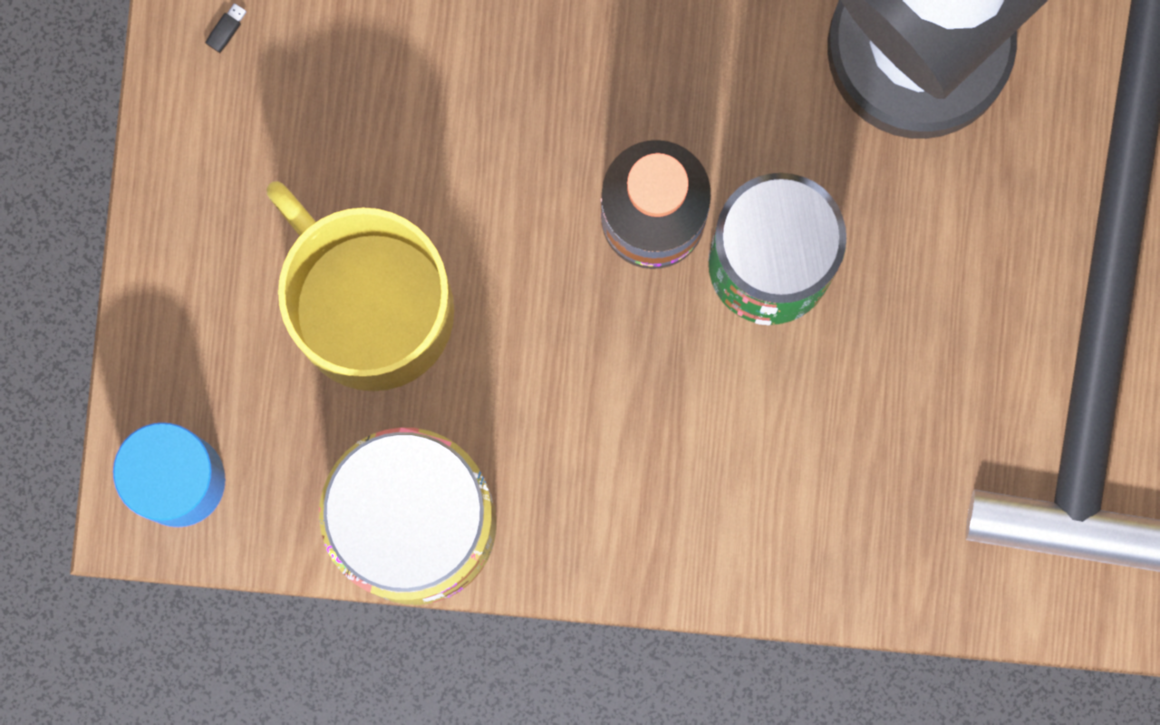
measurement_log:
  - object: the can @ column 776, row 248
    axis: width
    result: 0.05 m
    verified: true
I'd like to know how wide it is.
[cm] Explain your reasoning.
Actual size ≈ 5.0 cm (given)
There's nothing to calculate: the width is 5.0 cm.
